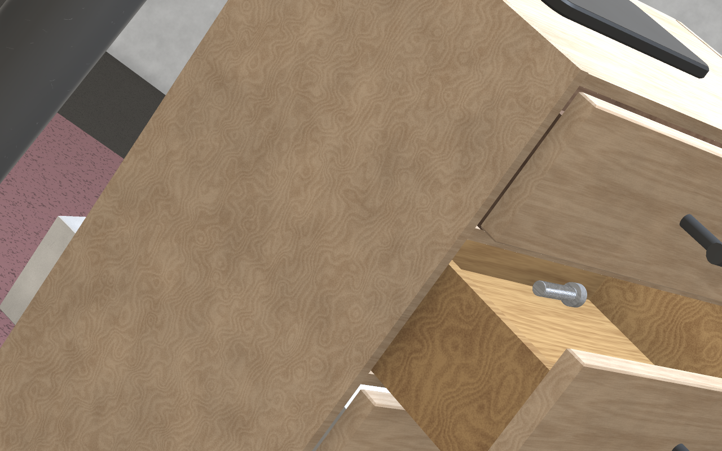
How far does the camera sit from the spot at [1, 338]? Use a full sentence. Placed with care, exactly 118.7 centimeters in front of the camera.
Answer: The z-distance from the camera to the spot at [1, 338] is 118.7 centimeters.
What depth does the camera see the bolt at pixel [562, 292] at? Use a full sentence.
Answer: Along the camera's viewing axis, the bolt at pixel [562, 292] is 104.3 centimeters out.
